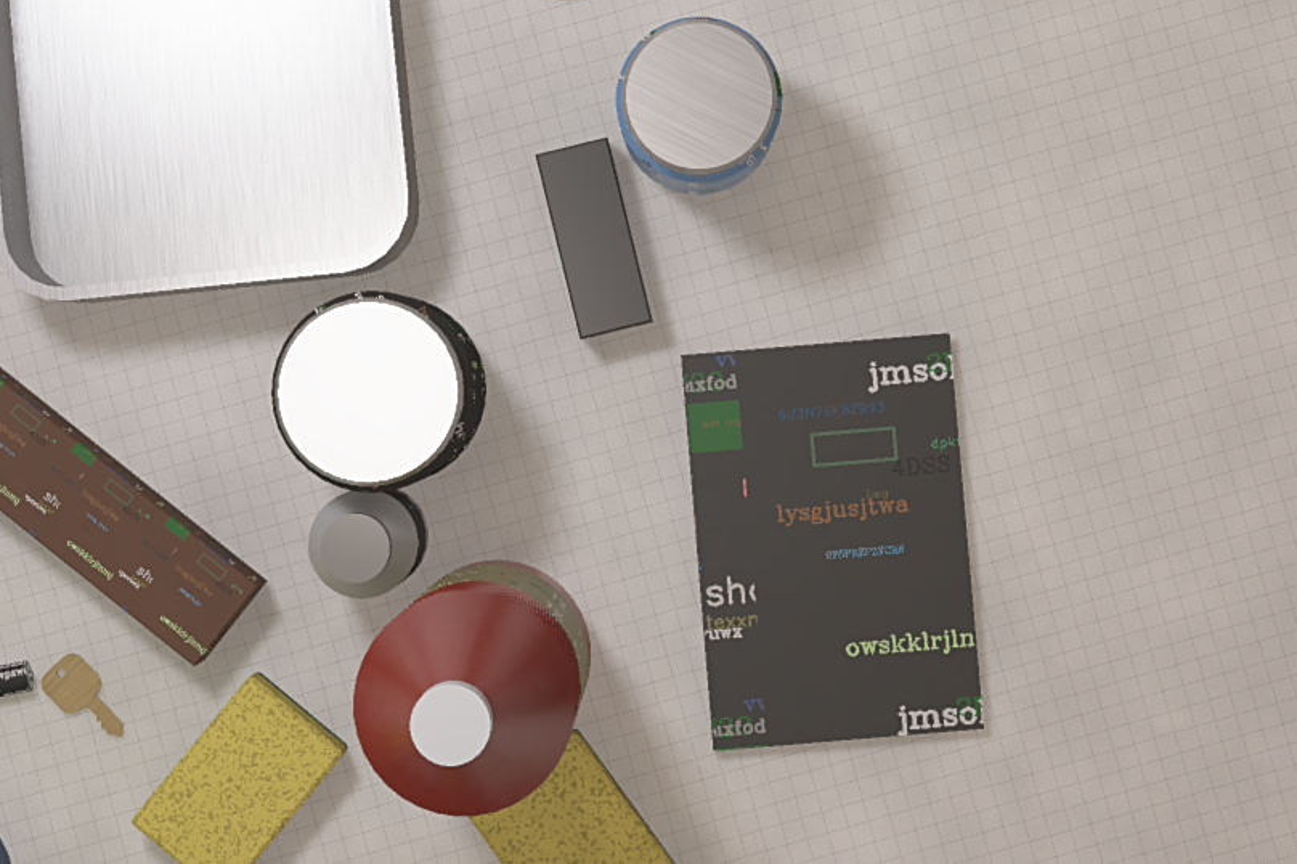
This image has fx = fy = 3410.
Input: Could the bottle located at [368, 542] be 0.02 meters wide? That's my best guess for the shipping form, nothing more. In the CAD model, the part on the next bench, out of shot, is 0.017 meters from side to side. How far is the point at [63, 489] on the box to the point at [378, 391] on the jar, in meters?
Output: Around 0.18 meters
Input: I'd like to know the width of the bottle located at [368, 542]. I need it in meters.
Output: Around 0.05 meters
